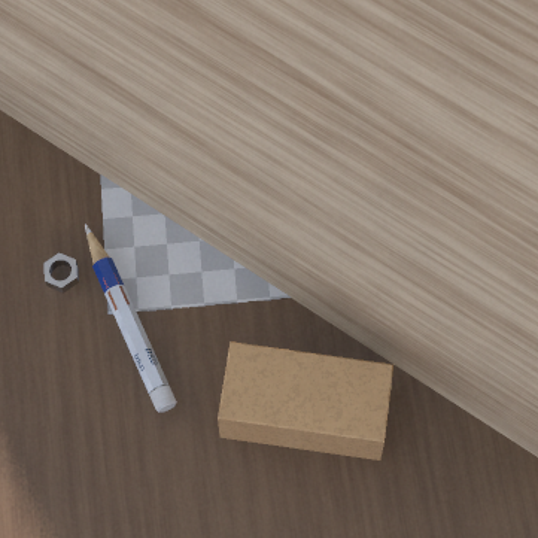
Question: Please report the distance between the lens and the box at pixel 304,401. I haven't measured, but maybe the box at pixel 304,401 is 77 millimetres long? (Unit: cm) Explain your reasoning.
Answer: True size ≈ 7.6 cm
Edge pixels: (223, 389), (387, 412)
Size in the image = √((387 - 223)² + (412 - 389)²) = 166 px
Focal length ≈ 1750 px
Distance = focal length · true size / size in the image = 1750 · 7.6 / 166 = 80.1 cm
